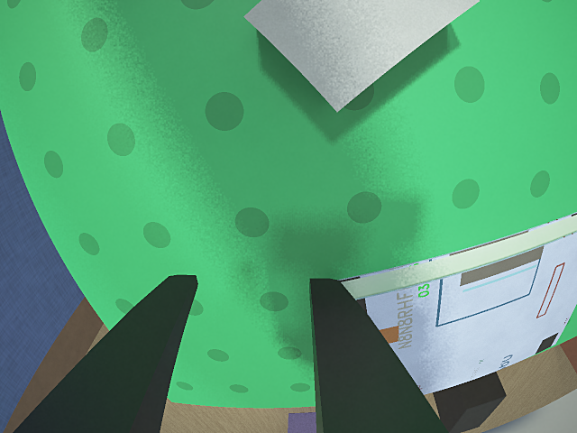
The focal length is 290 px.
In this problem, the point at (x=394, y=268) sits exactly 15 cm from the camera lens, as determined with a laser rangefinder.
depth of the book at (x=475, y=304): 14 cm
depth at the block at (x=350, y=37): 8 cm
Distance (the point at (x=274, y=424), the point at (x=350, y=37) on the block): 272 cm
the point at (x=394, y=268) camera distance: 15 cm
